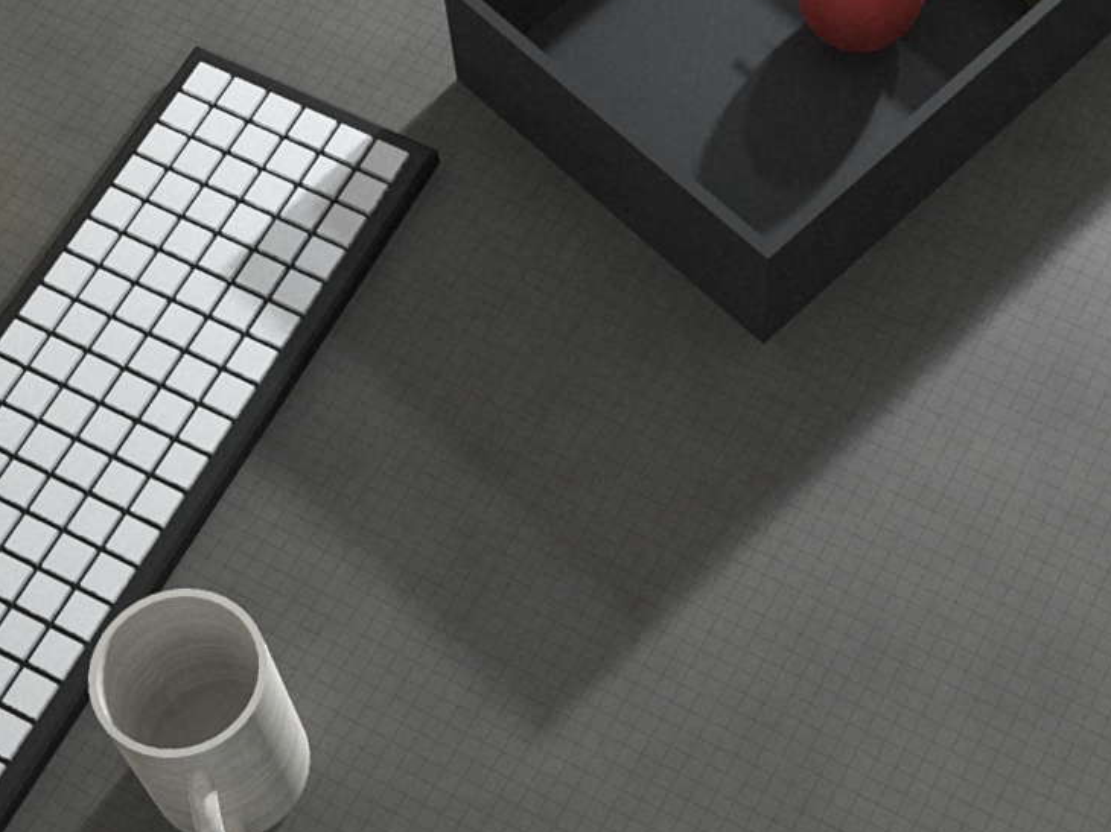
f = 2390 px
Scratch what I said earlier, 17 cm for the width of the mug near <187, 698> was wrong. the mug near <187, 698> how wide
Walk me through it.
Distance ≈ 88.7 cm
Edges: (140, 779), (282, 684)
Apparent size = √((282 - 140)² + (779 - 684)²) = 171 px
Real size = distance · apparent size / focal length = 88.7 · 171 / 2390 = 6.3 cm
